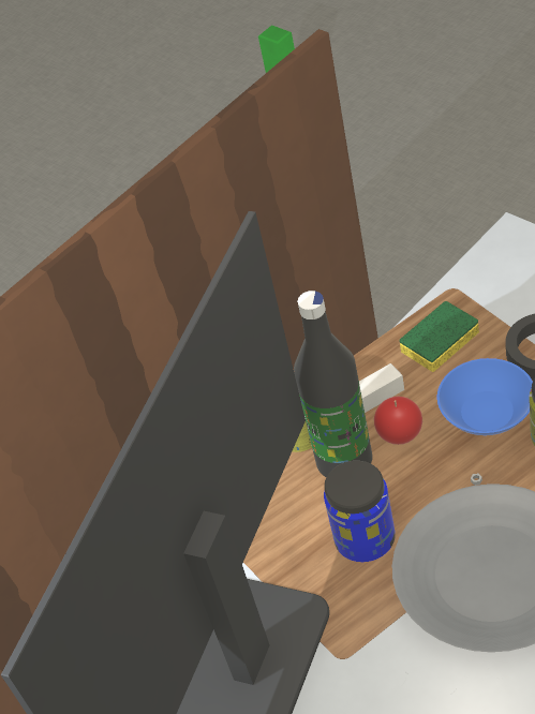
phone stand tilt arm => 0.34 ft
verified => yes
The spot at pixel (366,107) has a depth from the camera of 12 ft.
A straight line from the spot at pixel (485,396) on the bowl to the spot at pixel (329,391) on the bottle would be 1 ft long.
